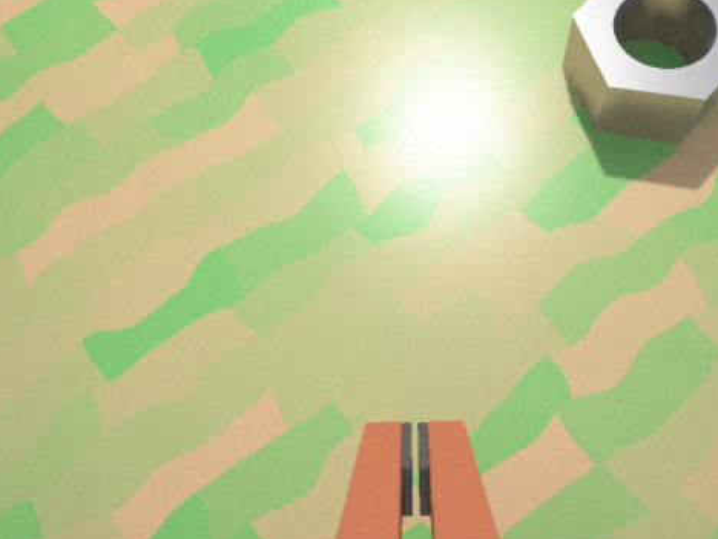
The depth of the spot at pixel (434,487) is 10 cm.
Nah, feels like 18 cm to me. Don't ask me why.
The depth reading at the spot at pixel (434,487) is 10 cm.
